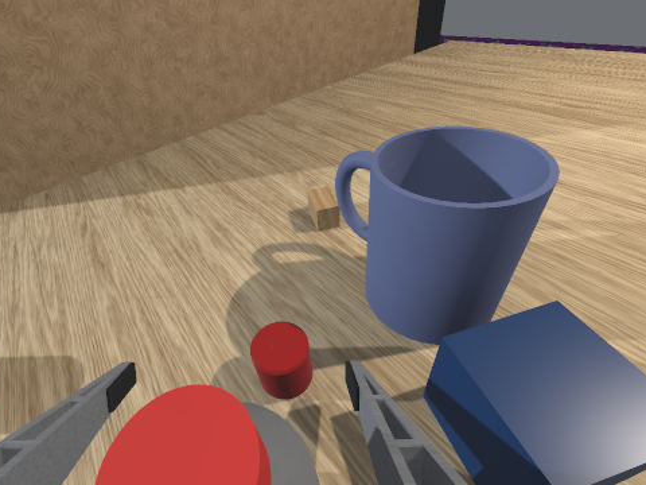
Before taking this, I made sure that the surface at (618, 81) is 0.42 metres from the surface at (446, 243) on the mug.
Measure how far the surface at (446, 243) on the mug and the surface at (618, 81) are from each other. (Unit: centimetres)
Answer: 42 cm
